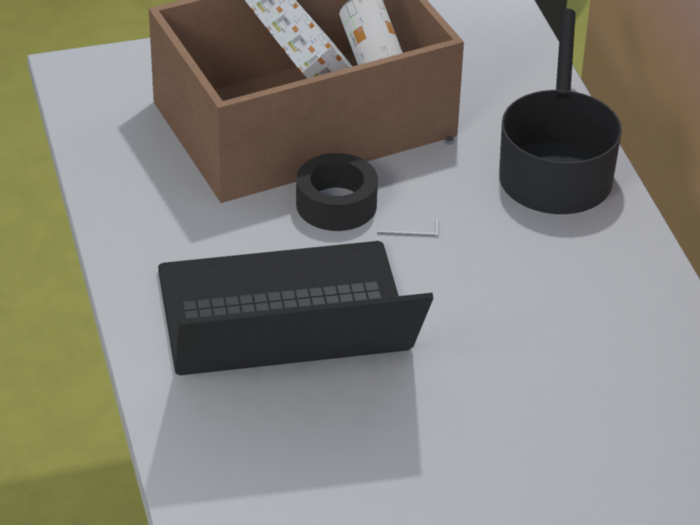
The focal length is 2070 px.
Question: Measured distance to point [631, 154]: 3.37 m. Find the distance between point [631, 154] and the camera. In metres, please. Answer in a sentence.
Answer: The camera sees point [631, 154] at a depth of 3.37 m.

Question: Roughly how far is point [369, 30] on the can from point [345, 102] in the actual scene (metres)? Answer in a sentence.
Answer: The 3D distance between point [369, 30] on the can and point [345, 102] comes to 0.12 m.

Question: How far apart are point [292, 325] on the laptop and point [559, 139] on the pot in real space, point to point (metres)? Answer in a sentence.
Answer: Measured point to point, point [292, 325] on the laptop and point [559, 139] on the pot are 0.68 m apart.

